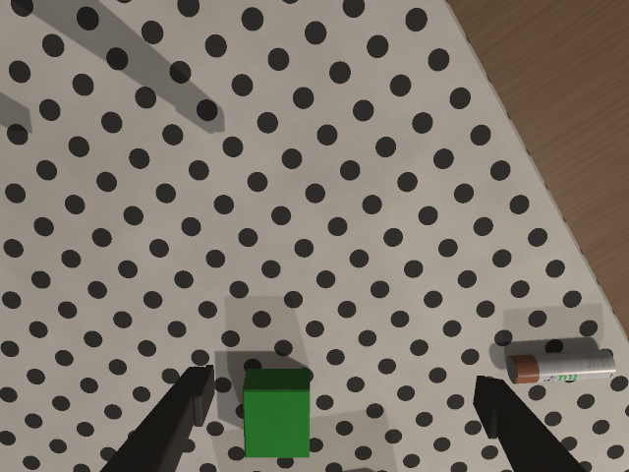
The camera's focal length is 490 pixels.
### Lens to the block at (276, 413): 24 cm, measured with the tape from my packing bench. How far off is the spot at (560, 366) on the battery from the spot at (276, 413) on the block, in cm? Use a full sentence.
The segment joining the spot at (276, 413) on the block and the spot at (560, 366) on the battery has a length of 14.3 cm.

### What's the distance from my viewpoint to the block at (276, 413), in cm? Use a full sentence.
The camera sees the block at (276, 413) at a depth of 24 cm.

